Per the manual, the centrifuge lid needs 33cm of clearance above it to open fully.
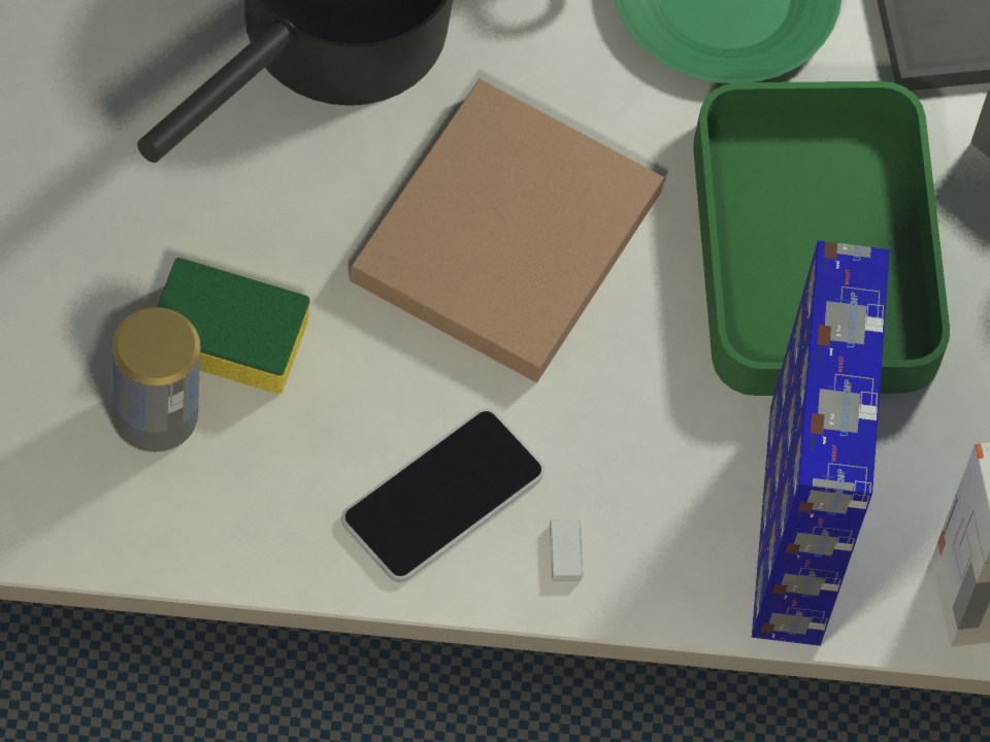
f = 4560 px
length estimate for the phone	15cm
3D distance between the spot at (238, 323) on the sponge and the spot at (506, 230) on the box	23cm
